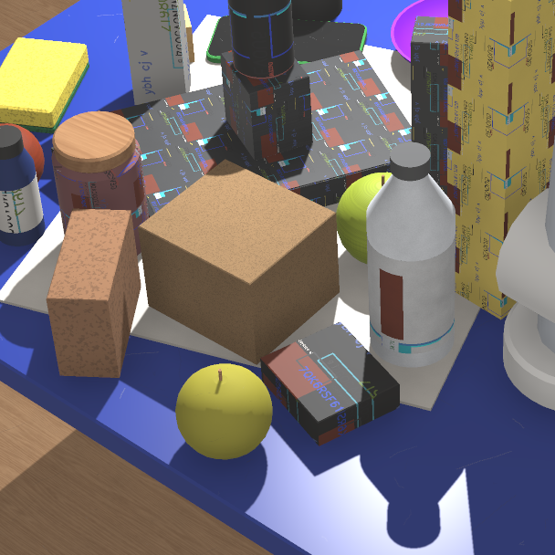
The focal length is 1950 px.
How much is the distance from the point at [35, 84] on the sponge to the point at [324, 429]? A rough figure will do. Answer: 52 centimetres
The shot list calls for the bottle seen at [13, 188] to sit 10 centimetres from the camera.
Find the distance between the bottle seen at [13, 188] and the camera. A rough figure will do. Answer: 163 centimetres
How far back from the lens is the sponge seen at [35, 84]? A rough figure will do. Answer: 180 centimetres
